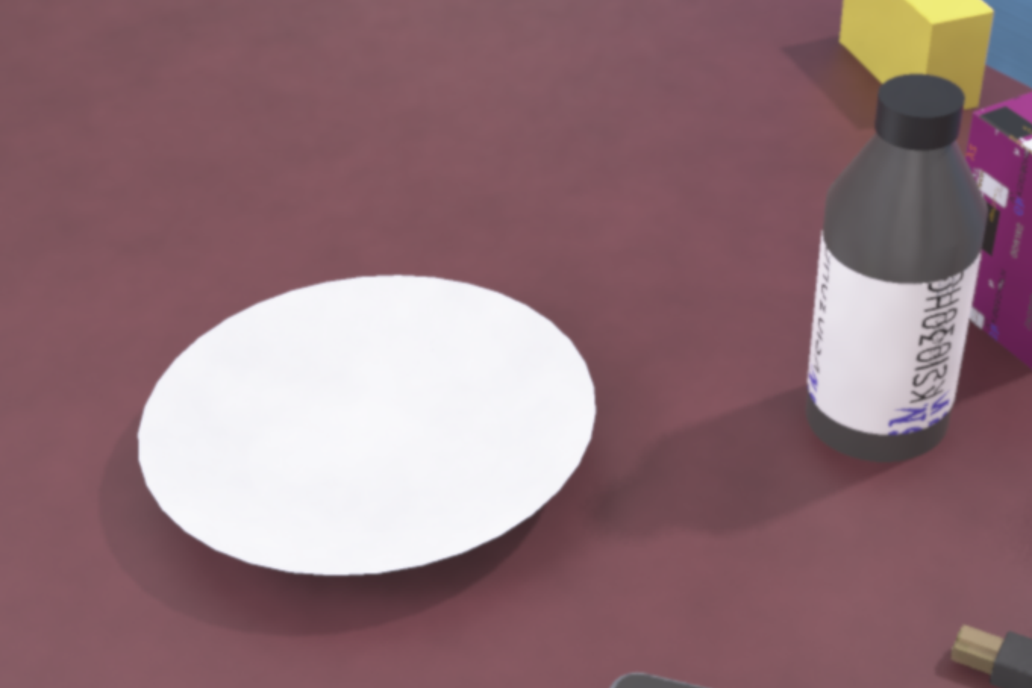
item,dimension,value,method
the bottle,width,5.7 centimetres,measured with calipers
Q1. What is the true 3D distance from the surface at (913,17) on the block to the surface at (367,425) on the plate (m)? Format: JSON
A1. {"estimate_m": 0.363}

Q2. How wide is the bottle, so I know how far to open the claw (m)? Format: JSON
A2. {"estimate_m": 0.057}

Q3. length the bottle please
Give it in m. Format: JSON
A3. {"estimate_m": 0.152}

